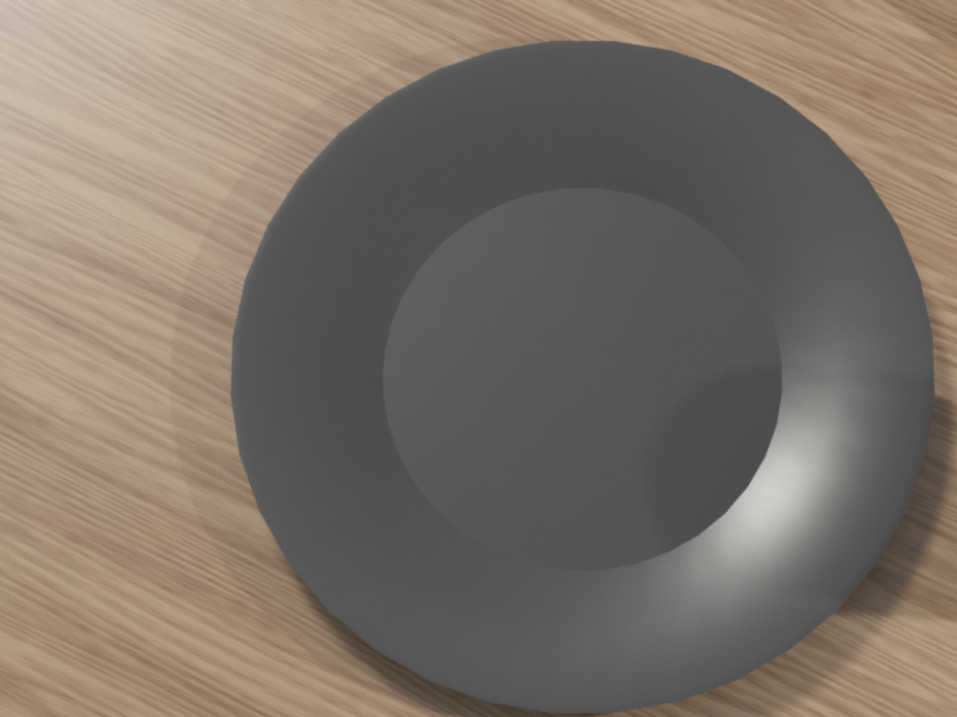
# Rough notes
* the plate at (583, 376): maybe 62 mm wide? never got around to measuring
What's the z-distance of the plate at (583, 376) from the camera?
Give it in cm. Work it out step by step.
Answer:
Real size ≈ 22.9 cm
Edges: (231, 376), (933, 376)
Size in pixels = 933 - 231 = 702 px
Focal length ≈ 2950 px
Depth = focal length × real size / size in pixels = 2950 × 22.9 / 702 = 96.2 cm
